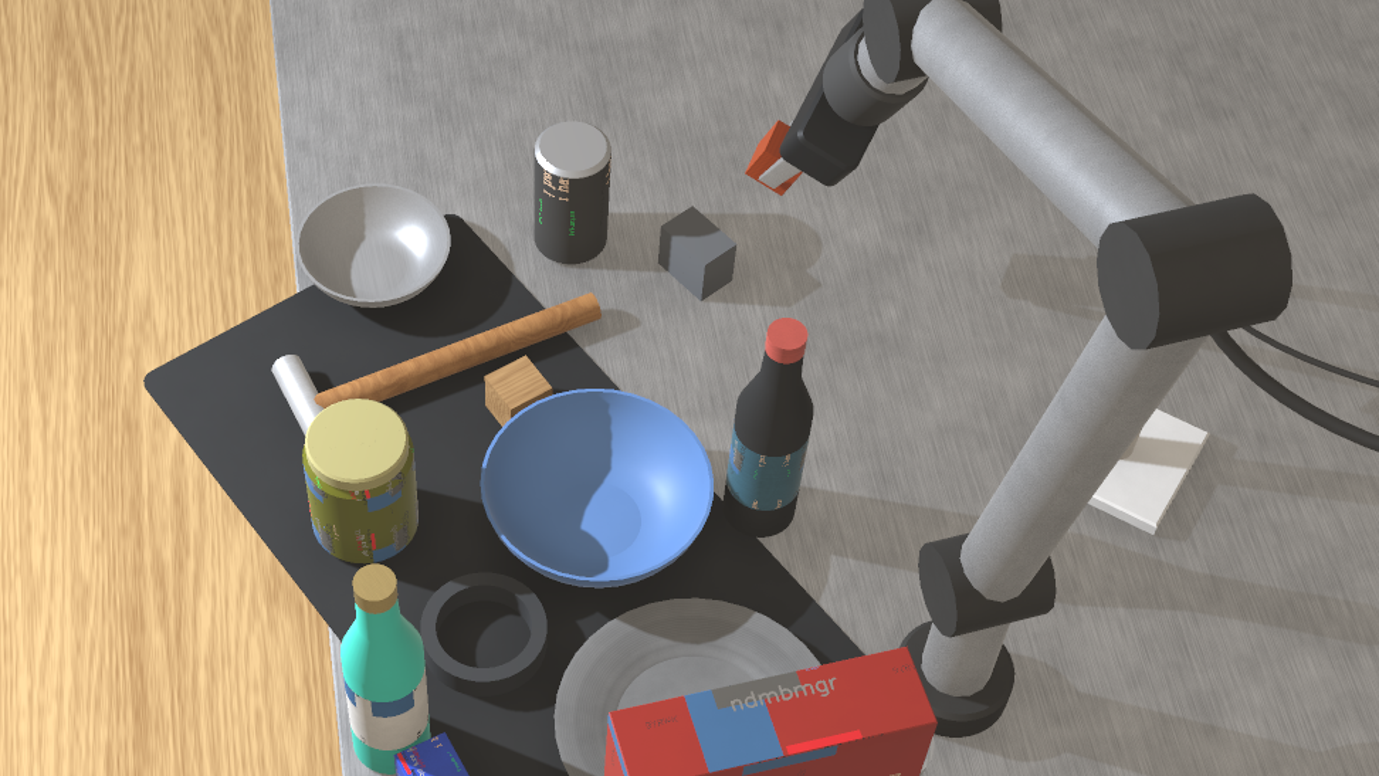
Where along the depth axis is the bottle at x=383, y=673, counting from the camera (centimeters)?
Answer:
approx. 152 centimetres
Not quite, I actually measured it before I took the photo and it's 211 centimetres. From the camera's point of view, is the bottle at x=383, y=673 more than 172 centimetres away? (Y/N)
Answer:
Y
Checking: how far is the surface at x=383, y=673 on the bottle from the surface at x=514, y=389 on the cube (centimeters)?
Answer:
approx. 50 centimetres
